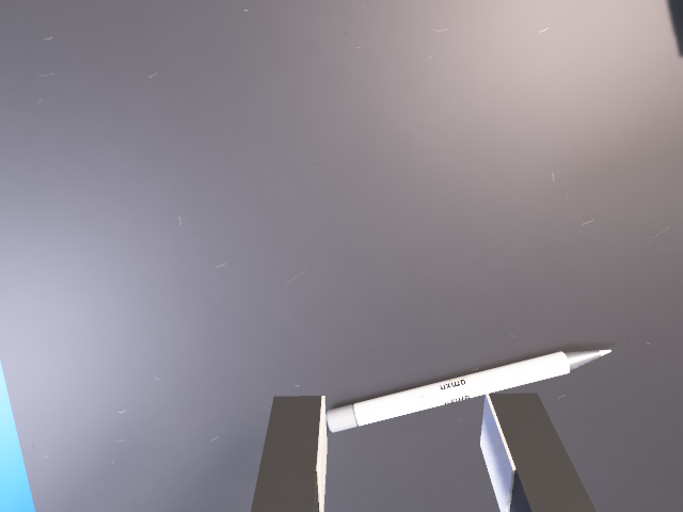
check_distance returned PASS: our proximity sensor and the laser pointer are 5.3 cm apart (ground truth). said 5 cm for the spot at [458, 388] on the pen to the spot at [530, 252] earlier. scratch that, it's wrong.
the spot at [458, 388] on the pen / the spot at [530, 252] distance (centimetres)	7
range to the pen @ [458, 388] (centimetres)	23
